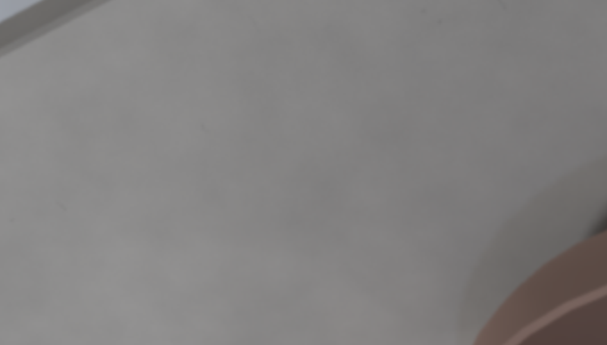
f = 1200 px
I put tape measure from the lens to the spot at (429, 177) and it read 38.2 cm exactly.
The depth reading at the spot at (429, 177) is 38.2 cm.
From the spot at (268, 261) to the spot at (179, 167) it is 4.7 cm.
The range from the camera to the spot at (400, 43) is 35.5 cm.
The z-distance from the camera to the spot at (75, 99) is 37.5 cm.
